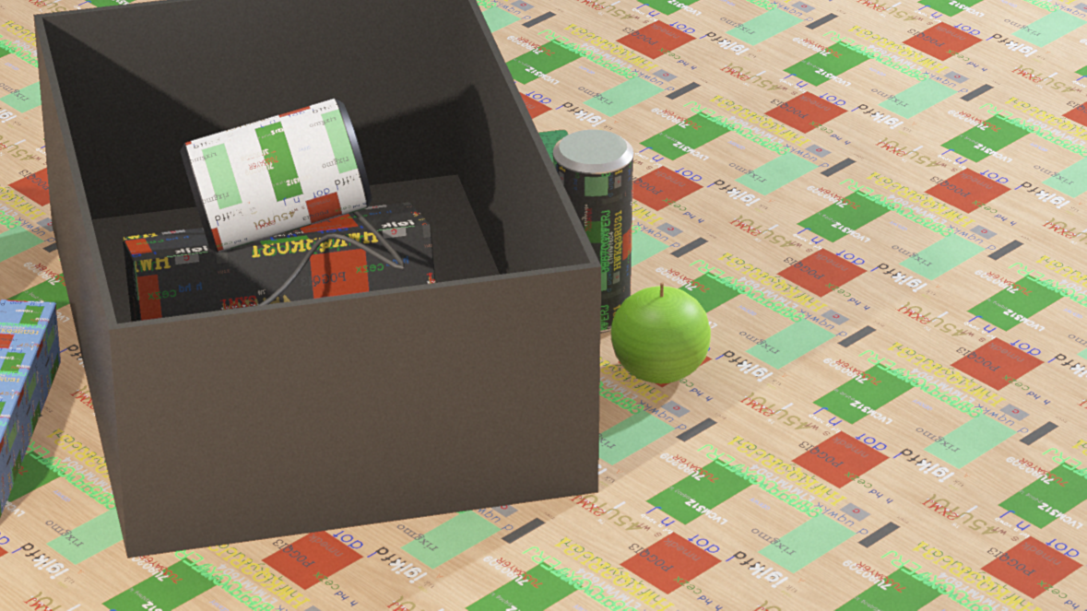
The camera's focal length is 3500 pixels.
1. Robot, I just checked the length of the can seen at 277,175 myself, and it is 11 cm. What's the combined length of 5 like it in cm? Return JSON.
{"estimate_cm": 55}
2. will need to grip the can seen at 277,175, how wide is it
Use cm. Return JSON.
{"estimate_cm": 7}
